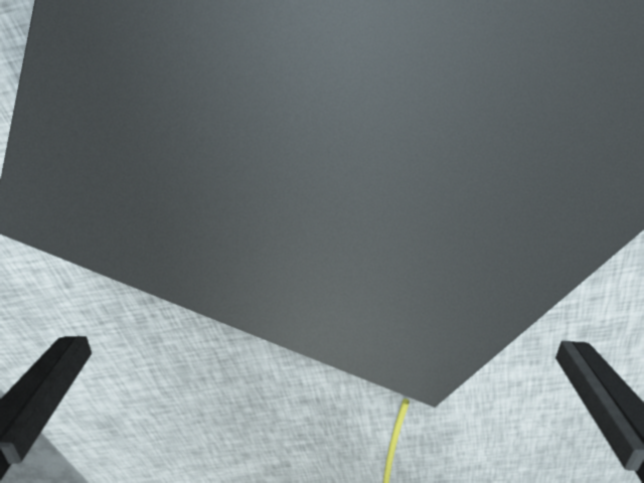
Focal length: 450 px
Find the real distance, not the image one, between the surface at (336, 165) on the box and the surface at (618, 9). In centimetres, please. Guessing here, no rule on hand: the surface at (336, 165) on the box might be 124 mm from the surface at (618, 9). ~11.1cm
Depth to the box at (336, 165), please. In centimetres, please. ~18.5cm
